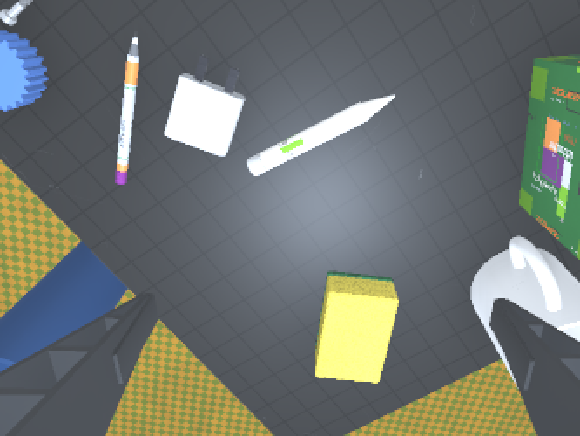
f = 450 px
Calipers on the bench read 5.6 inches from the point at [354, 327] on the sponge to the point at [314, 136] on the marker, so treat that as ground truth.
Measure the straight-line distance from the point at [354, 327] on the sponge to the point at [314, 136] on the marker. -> 5.6 inches.
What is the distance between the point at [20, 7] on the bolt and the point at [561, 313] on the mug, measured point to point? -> 14.7 inches.
